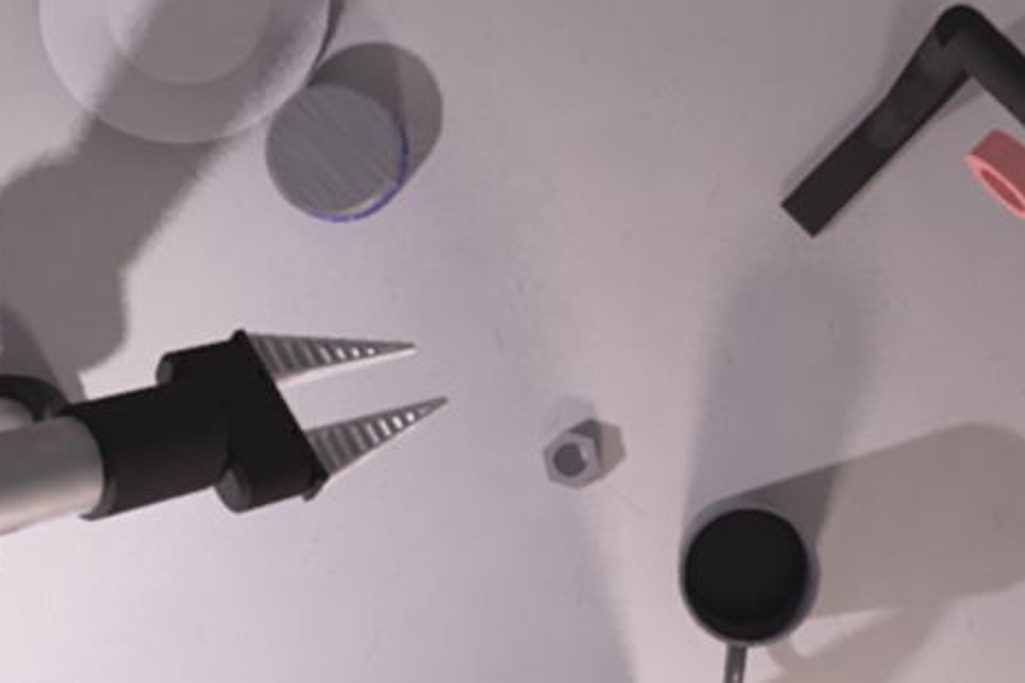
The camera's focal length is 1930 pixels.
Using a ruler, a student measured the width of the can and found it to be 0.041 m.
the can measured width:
0.041 m.
